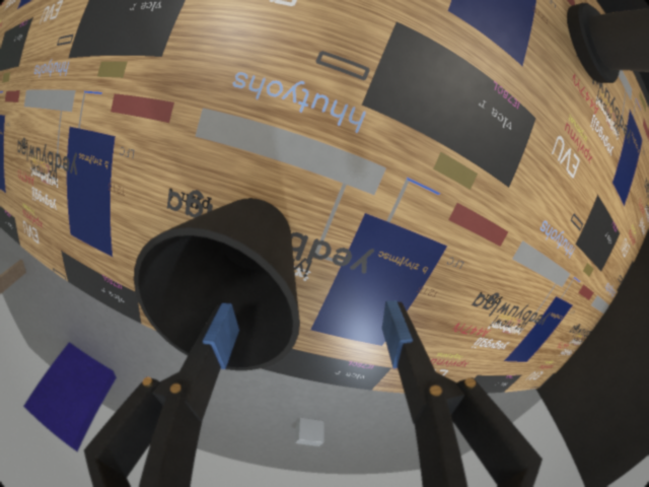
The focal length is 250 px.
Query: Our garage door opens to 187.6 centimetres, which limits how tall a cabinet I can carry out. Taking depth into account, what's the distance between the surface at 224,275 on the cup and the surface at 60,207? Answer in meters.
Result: 0.223 m
